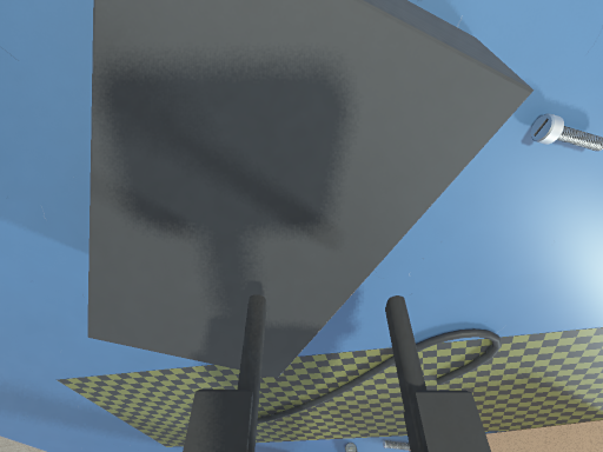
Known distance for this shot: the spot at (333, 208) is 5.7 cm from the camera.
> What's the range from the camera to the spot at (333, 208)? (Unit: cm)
5.7
